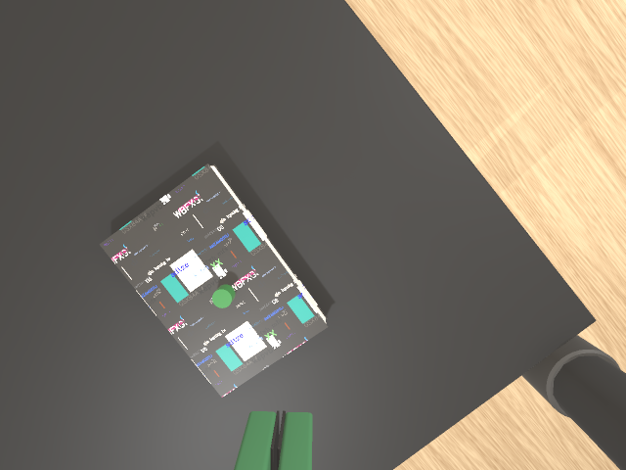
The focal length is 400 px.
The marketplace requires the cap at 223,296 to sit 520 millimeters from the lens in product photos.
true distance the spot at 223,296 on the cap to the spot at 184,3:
317 millimeters
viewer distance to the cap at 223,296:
432 millimeters
